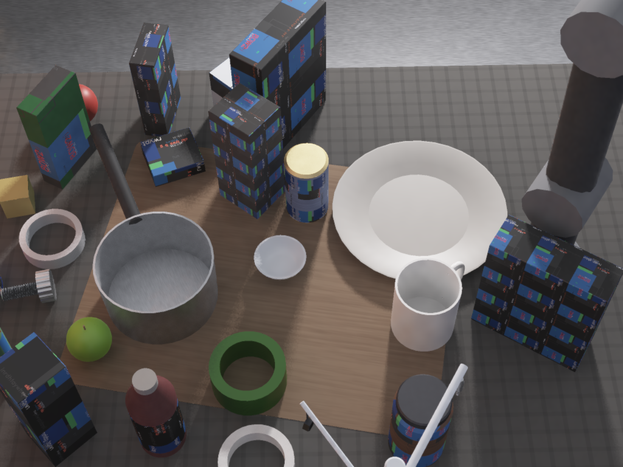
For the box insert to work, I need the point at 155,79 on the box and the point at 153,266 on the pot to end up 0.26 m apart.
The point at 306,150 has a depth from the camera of 1.48 m.
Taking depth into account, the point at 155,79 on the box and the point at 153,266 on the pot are 0.29 m apart.
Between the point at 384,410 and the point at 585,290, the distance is 0.32 m.
